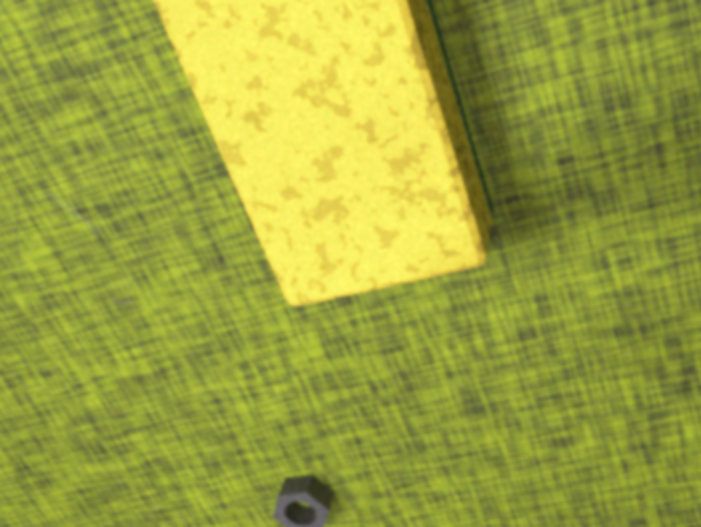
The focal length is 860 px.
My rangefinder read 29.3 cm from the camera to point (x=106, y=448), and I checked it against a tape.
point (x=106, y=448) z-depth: 29.3 cm
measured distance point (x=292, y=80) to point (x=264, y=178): 2.4 cm
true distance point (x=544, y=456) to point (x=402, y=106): 12.8 cm
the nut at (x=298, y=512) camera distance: 28.5 cm
